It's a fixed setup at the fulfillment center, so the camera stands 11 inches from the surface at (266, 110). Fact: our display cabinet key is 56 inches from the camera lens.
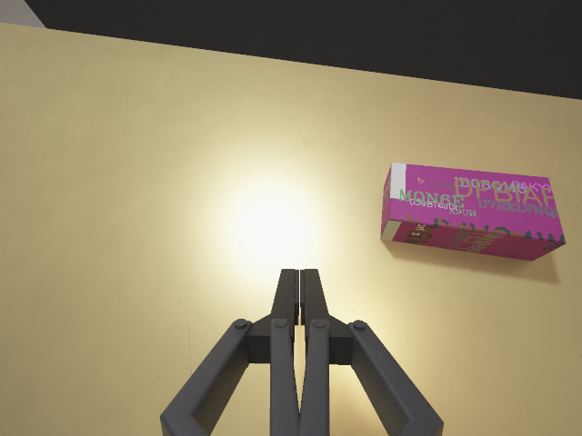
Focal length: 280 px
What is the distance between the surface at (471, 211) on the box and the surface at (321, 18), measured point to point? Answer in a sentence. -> I get 24.5 inches.
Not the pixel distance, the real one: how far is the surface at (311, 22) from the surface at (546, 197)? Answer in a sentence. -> It comes to 25 inches.
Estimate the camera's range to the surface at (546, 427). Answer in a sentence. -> The depth is 5.6 inches.
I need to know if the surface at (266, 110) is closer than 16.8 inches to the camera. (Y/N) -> Y
